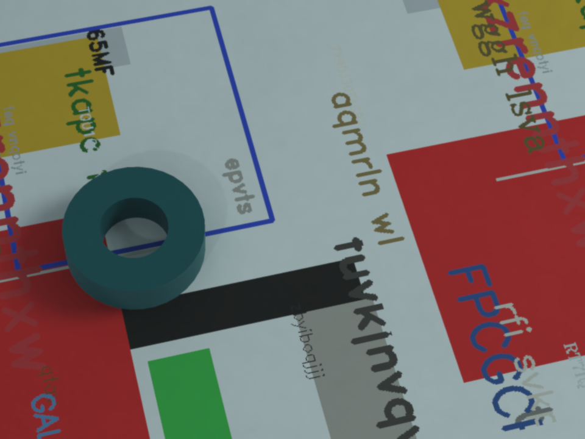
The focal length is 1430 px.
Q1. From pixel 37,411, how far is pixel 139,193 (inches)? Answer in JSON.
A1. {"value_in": 4.4}

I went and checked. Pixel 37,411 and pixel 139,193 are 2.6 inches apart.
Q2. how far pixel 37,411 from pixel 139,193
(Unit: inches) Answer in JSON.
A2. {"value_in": 2.6}

